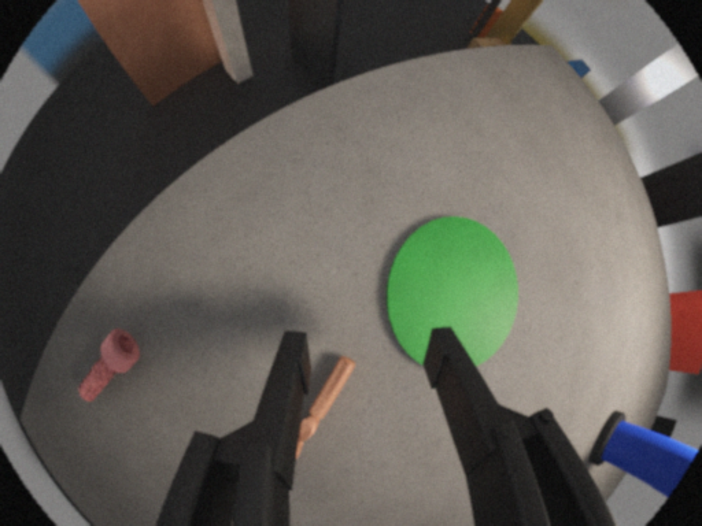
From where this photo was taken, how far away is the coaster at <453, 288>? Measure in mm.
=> 138
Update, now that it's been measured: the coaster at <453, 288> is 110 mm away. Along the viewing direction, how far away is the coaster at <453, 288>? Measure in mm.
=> 110
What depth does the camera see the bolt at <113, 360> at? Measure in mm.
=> 70
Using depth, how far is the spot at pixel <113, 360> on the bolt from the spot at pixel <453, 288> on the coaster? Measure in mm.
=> 170
